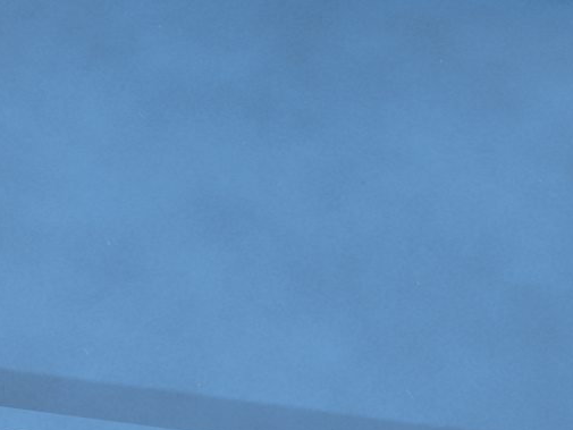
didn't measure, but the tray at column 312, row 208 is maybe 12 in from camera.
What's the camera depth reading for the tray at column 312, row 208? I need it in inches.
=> The tray at column 312, row 208 sits about 15.9 in away.
